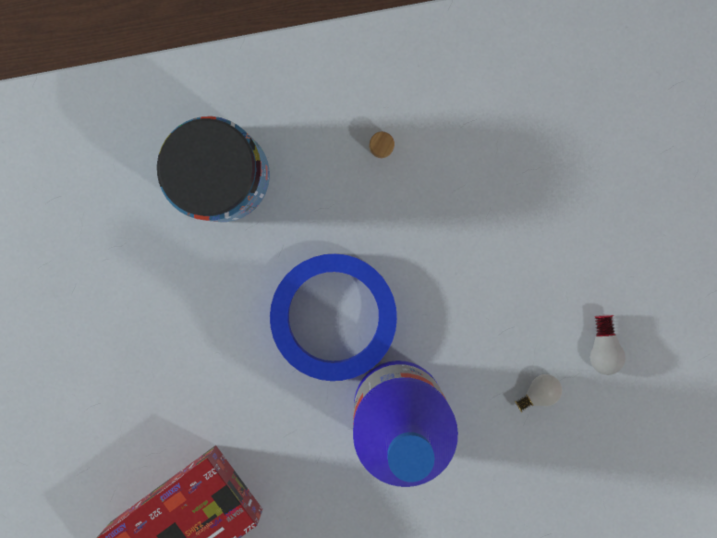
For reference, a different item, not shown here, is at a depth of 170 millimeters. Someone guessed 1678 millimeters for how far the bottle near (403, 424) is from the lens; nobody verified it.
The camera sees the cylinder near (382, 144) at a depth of 1201 millimeters.
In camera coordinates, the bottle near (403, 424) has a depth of 986 millimeters.
